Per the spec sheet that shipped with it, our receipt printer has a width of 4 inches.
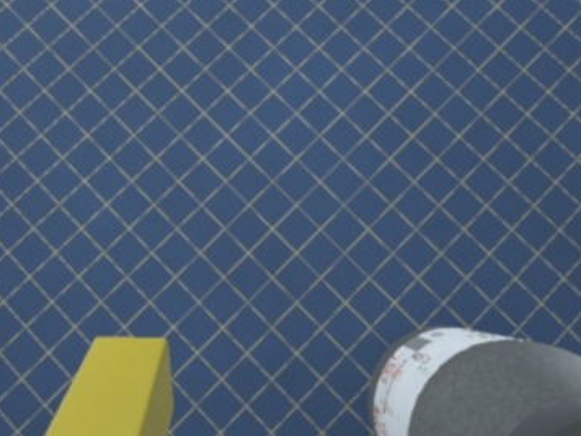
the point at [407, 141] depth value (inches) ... 9
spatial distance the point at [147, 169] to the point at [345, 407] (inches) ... 4
